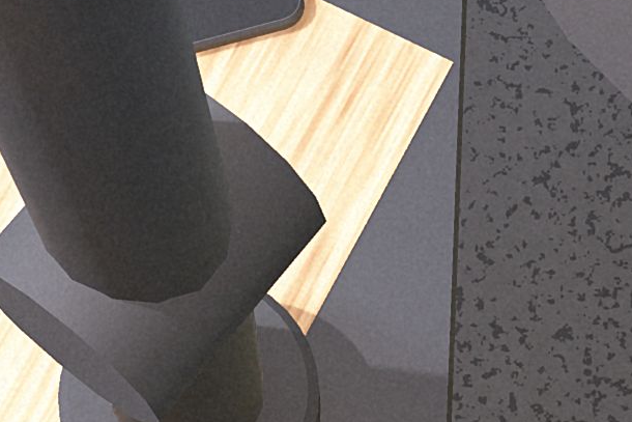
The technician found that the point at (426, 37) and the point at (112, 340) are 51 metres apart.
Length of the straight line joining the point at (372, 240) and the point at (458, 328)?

Roughly 0.698 metres in a straight line.

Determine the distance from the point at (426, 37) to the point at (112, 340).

About 0.313 metres, going by the photo. Is 51 metres a typo?

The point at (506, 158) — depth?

The depth is 1.665 metres.

